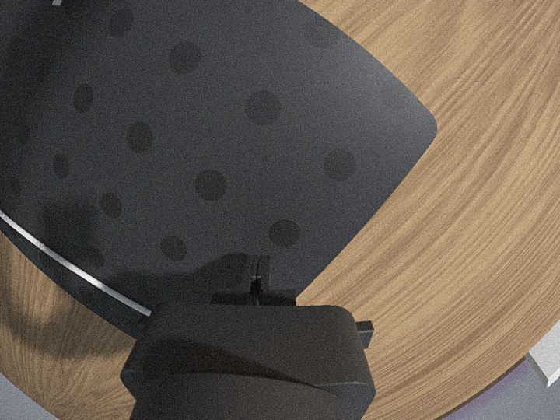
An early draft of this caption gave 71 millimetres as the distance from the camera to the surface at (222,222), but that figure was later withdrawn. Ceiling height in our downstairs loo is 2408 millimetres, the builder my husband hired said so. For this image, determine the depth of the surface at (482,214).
138 millimetres
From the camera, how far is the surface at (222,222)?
137 millimetres
